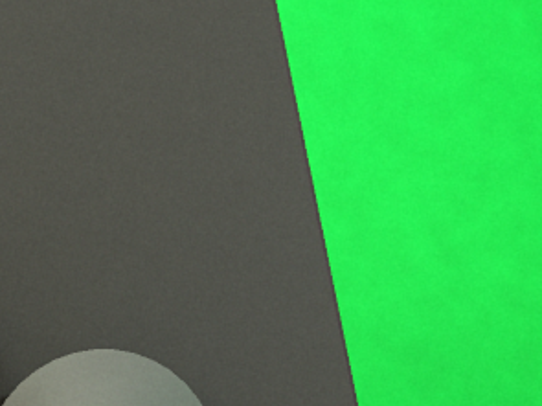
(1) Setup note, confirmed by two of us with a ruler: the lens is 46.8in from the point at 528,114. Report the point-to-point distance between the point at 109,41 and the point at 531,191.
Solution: About 40.3in.
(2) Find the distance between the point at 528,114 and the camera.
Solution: 46.8in.
